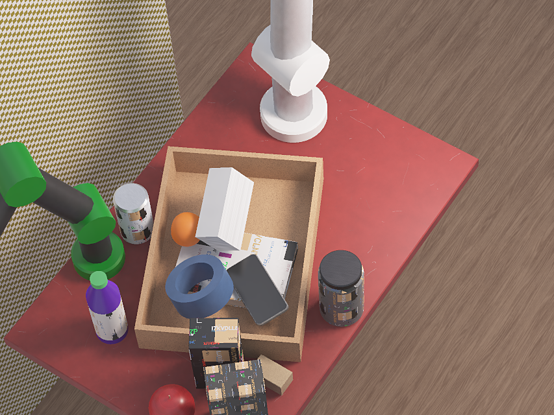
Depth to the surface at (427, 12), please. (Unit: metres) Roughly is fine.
Approximately 4.6 m
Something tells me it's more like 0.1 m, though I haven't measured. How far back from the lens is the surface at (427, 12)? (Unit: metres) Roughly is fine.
Approximately 4.6 m
